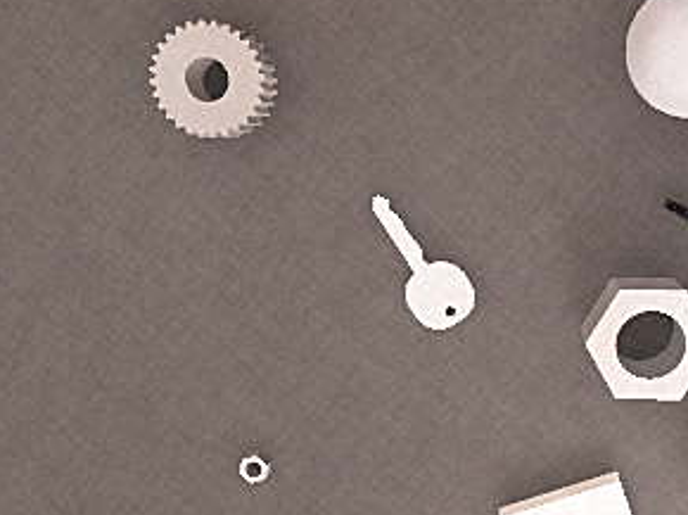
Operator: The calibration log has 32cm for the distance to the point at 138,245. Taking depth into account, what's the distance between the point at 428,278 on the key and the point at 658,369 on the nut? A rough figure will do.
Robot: 10cm.
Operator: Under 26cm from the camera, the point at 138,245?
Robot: No.
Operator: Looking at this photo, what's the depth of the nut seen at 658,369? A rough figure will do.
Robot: 27cm.
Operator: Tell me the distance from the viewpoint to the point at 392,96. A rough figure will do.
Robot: 29cm.
